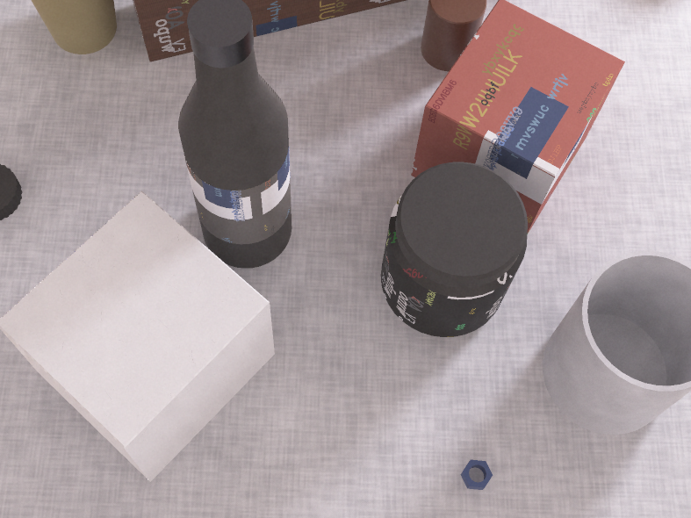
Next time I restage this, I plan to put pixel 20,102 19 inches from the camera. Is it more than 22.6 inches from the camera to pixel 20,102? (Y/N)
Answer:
Y
